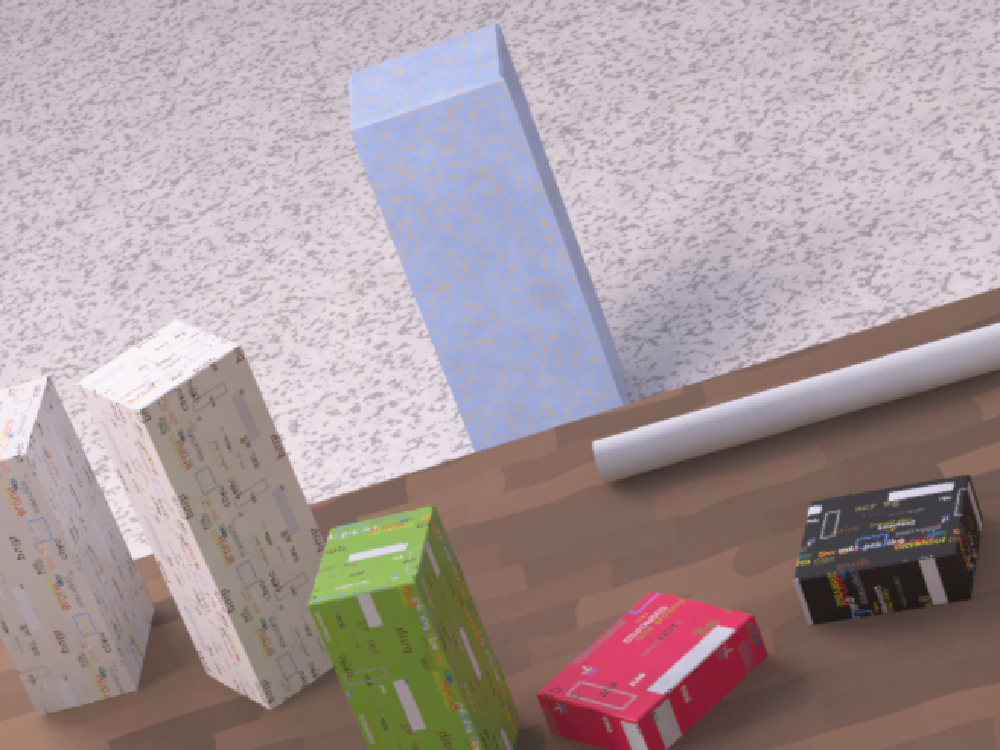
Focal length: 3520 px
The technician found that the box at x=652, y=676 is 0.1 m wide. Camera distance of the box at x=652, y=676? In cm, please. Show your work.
True size ~ 10.0 cm (given)
Edges: (579, 741), (727, 609)
Apparent size = sqrt((727 - 579)**2 + (741 - 609)**2) = 198 px
Depth = focal length * true size / apparent size = 3520 * 10.0 / 198 = 177.8 cm
